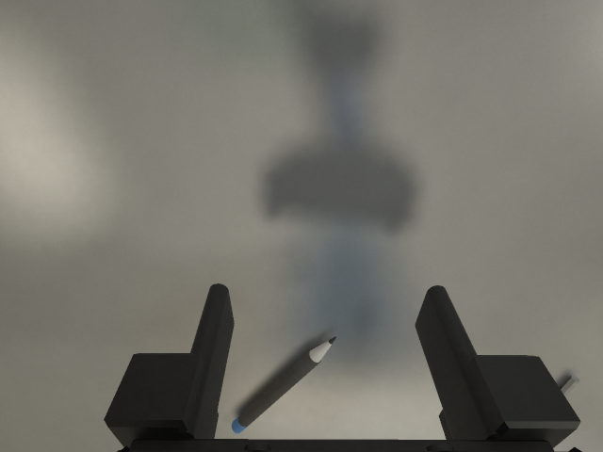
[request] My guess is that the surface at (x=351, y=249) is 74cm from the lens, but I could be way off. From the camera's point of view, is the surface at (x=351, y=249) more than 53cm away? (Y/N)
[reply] N
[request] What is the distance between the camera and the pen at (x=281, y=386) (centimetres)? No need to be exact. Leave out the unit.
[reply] 18
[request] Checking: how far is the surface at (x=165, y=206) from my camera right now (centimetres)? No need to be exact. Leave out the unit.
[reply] 14
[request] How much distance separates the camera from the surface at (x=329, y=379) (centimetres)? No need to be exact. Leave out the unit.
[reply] 19
